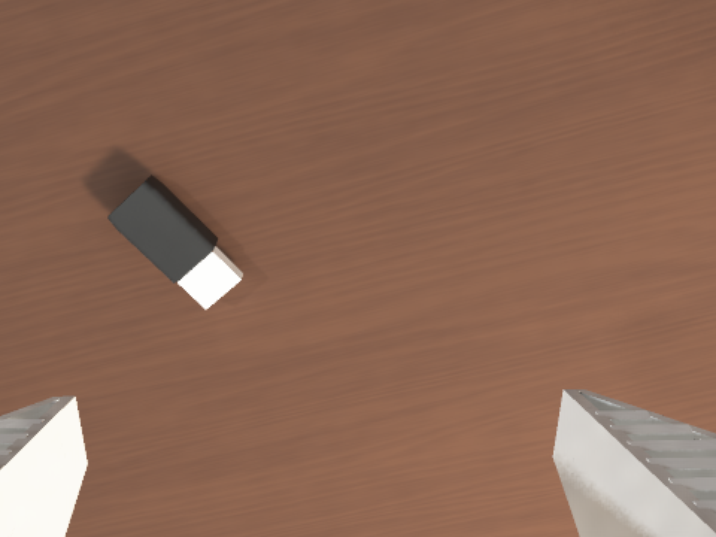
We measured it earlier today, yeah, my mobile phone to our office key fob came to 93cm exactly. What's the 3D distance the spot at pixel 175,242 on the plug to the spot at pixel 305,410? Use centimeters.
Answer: Roughly 10.9cm
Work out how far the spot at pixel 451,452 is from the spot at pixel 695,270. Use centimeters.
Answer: Roughly 14.3cm
